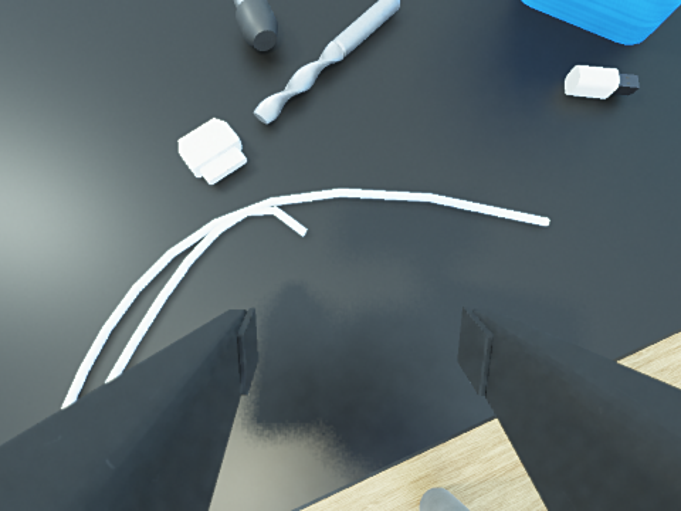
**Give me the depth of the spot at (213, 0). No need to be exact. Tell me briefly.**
The depth is 22 cm.

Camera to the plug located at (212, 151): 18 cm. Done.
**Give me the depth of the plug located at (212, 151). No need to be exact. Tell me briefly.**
18 cm from the camera.

